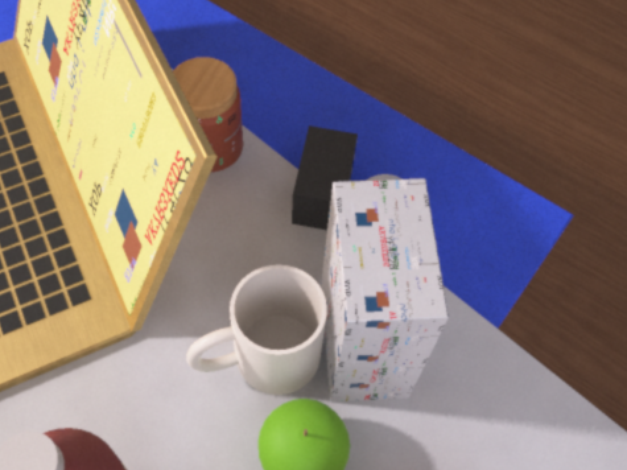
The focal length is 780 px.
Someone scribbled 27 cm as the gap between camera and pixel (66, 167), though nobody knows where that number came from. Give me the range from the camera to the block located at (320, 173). 65.1 cm
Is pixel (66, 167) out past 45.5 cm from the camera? yes
